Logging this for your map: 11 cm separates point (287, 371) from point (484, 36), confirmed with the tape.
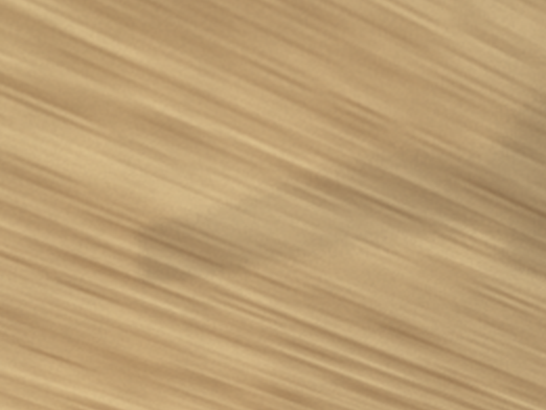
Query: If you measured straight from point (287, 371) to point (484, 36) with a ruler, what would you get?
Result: 11 cm
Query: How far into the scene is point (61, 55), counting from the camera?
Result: ~19.5 cm
